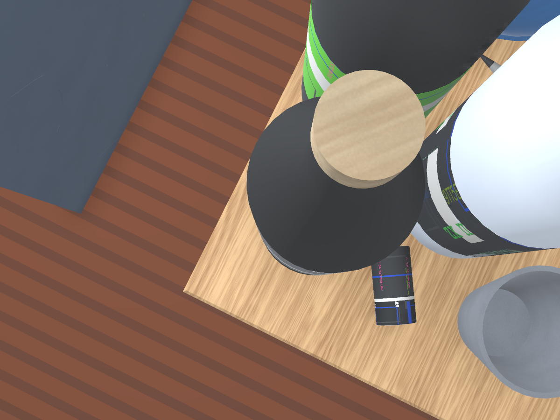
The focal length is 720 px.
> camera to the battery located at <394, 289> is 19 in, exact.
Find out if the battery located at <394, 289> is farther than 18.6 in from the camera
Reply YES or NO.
YES
